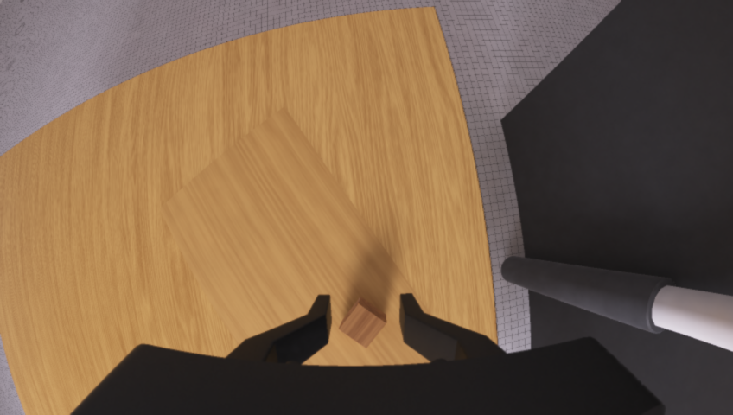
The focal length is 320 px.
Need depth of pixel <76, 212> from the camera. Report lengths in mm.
around 387mm
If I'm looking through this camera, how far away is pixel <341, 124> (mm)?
around 378mm
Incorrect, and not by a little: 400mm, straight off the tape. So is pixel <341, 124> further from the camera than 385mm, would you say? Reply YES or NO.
YES
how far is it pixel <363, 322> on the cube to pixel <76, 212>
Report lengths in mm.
around 551mm
